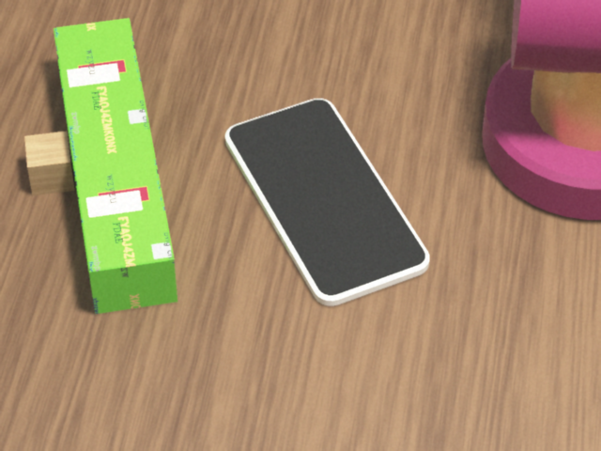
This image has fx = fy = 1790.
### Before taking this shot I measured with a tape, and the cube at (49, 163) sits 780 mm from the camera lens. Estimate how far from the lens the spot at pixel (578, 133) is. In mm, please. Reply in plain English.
That's 769 mm.

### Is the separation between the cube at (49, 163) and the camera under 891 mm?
Yes.

